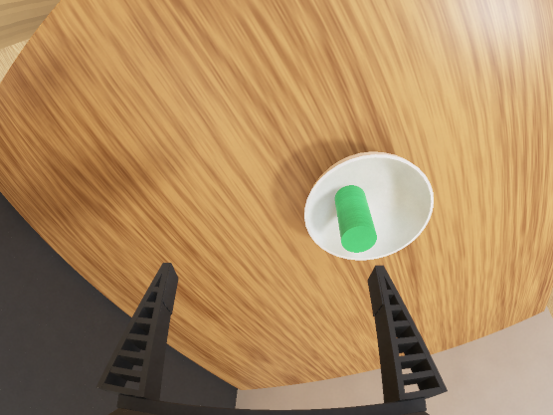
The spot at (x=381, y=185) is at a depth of 32.7 centimeters.
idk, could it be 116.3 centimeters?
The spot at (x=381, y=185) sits 32.7 centimeters from the camera.
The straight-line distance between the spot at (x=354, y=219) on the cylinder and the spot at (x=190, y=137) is 18.5 centimeters.
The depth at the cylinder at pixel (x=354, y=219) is 28.4 centimeters.
